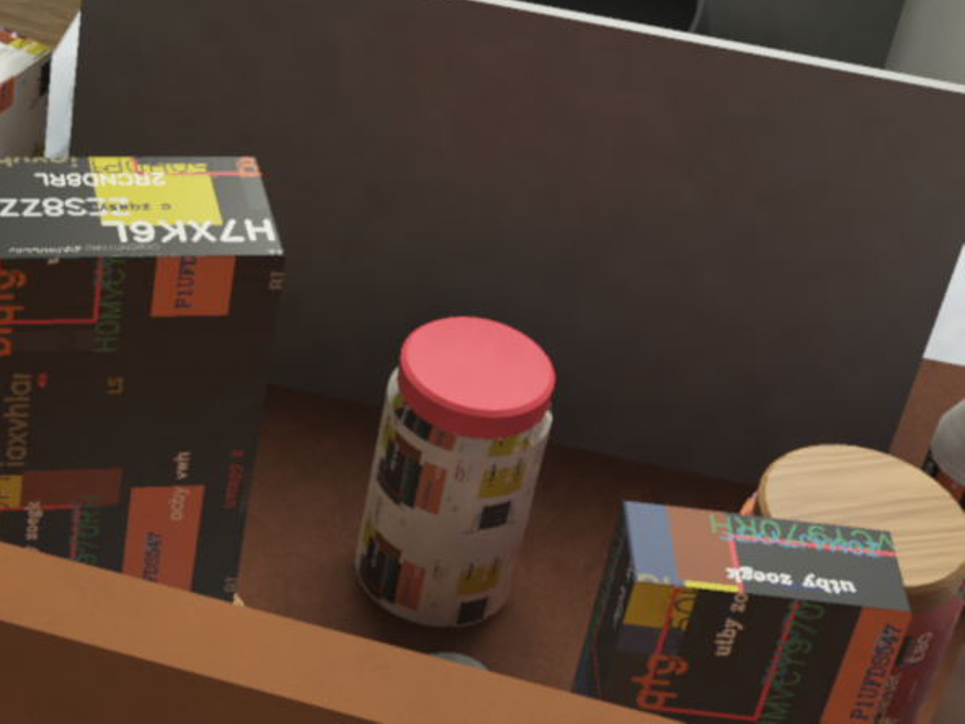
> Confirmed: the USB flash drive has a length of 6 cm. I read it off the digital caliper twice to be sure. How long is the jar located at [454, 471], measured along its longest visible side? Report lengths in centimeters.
about 12.9 centimeters
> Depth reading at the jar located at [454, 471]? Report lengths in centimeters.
about 90.3 centimeters
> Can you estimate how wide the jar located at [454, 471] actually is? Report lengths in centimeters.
about 6.3 centimeters
